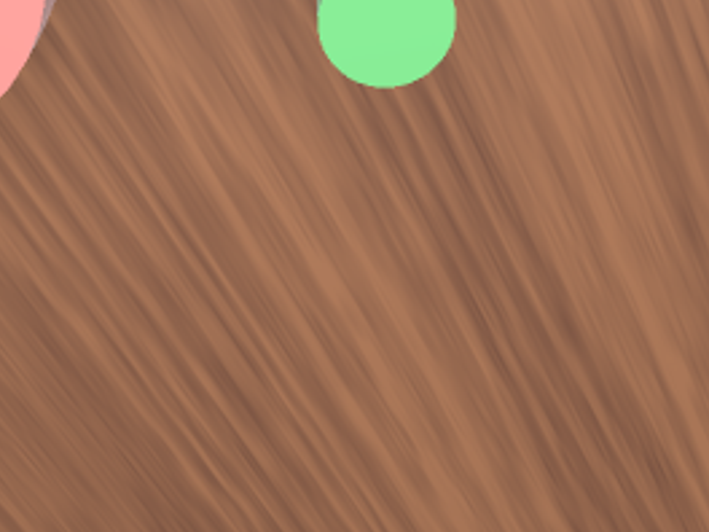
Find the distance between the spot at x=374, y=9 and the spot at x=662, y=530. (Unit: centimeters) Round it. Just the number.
22
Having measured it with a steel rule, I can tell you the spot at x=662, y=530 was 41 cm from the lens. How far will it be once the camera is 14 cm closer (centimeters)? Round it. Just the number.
27
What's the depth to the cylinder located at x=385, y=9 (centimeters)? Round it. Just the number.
29
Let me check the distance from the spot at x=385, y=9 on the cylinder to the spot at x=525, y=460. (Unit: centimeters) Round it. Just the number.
17
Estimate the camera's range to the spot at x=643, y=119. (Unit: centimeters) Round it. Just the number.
33
